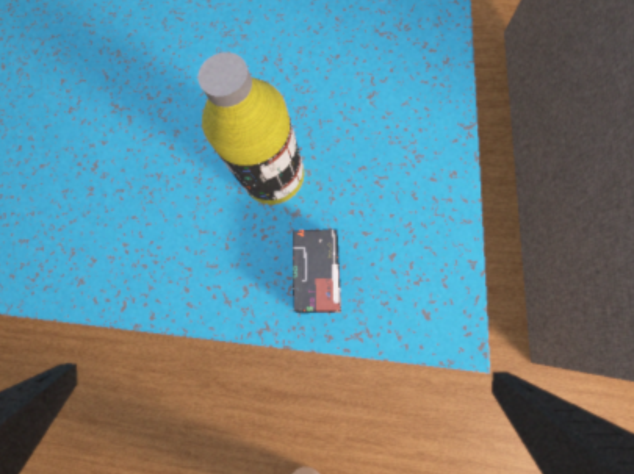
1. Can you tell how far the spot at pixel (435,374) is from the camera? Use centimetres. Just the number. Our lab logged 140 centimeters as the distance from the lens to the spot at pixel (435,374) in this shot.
140
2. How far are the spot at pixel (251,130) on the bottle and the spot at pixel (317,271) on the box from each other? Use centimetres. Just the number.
15.9
